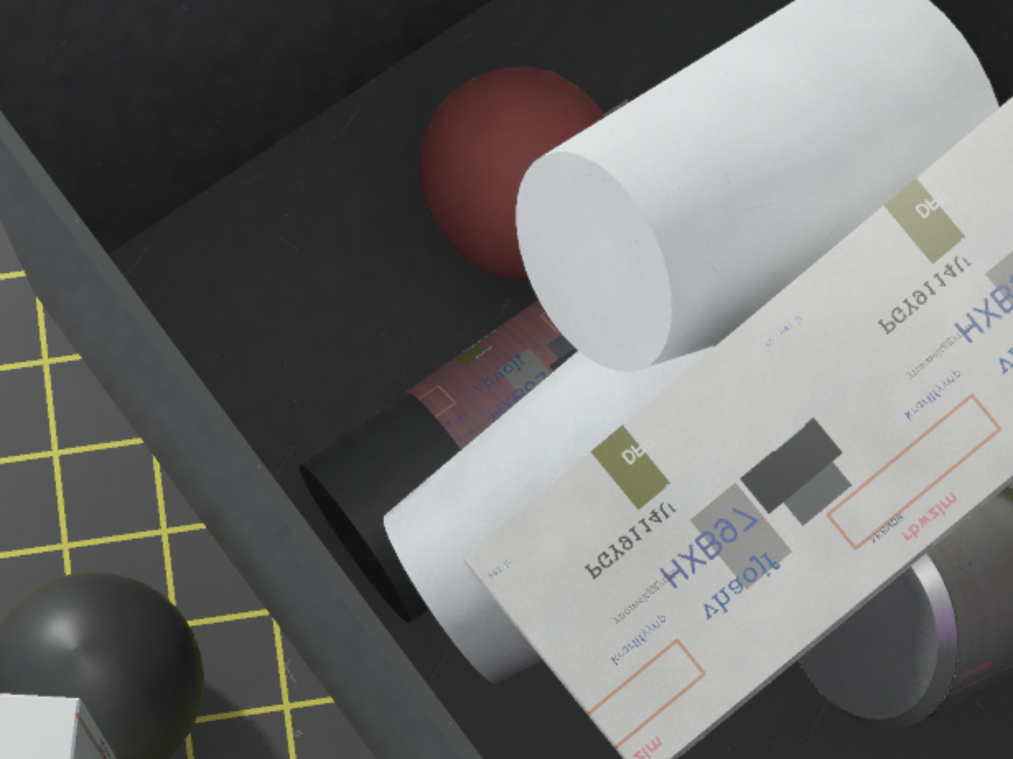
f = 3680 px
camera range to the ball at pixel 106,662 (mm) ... 1095
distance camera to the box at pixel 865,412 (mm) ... 928
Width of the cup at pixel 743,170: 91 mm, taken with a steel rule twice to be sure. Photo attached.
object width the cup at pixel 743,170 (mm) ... 91
